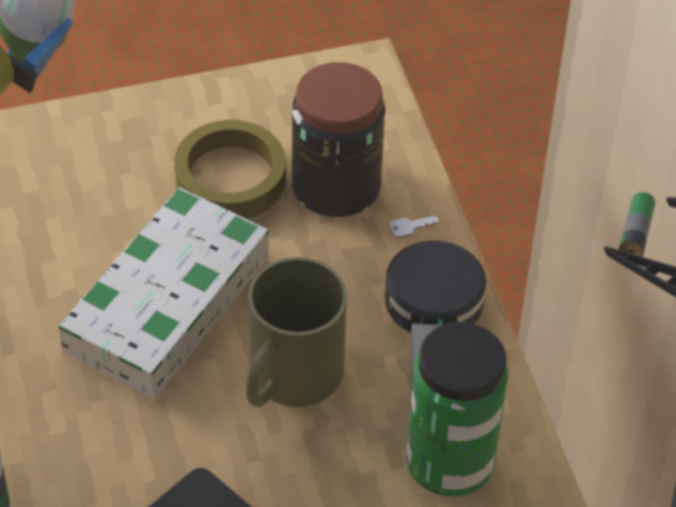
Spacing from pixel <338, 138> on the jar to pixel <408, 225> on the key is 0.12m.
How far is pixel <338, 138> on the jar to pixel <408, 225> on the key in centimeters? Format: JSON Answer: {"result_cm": 12}
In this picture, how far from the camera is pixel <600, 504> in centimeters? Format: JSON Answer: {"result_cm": 211}
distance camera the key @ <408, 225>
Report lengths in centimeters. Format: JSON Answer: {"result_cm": 168}
